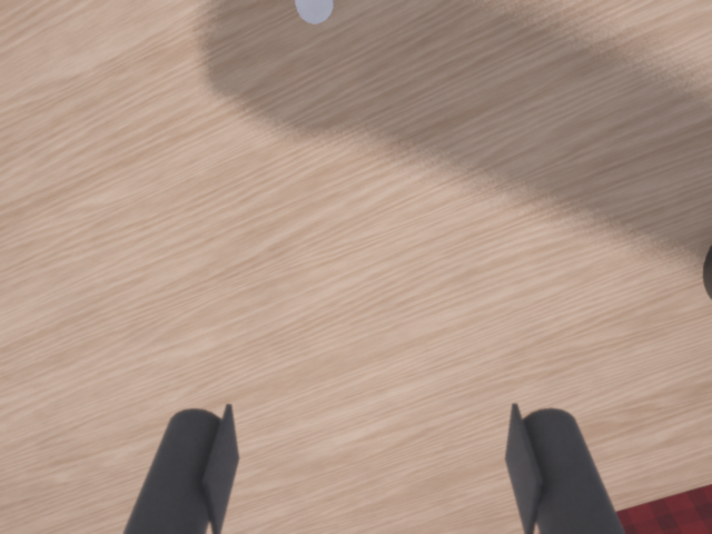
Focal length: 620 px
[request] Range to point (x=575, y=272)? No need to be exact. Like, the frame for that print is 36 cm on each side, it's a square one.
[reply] 42 cm.
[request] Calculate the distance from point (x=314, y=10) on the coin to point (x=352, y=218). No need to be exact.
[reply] 13 cm.
